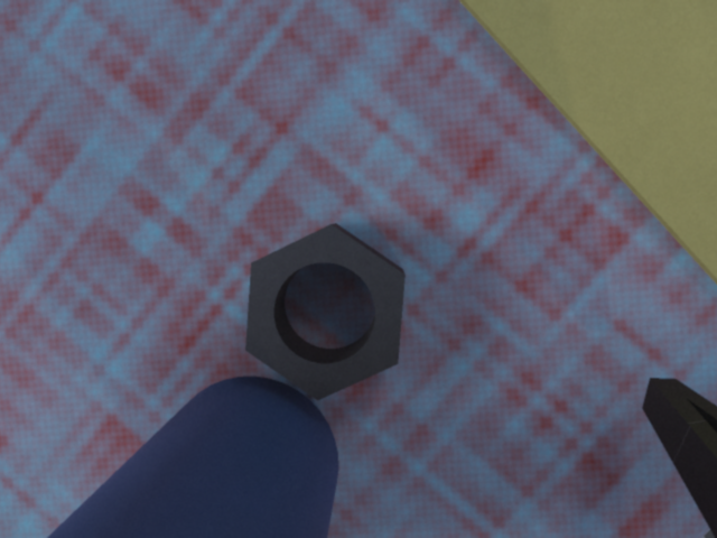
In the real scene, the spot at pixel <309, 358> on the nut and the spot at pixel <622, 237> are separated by 0.059 m, point to point.
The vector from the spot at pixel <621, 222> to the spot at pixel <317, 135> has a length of 0.056 m.
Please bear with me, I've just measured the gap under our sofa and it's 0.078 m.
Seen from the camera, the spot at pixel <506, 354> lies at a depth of 0.134 m.
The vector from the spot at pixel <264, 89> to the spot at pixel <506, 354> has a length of 0.065 m.
